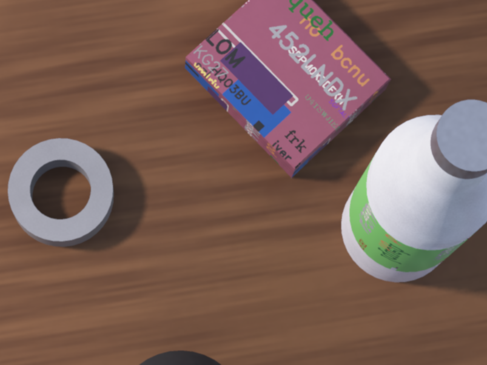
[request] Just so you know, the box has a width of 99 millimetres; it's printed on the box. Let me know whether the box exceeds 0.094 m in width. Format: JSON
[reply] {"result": true}
